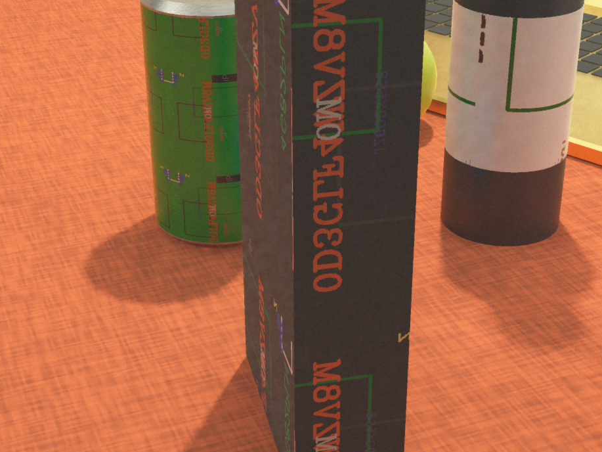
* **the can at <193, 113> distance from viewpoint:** 516 mm
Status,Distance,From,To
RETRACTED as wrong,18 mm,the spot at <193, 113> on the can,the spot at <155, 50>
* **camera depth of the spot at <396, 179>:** 340 mm
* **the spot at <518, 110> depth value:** 519 mm
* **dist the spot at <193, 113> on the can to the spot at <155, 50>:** 33 mm
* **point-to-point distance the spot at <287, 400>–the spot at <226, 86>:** 179 mm
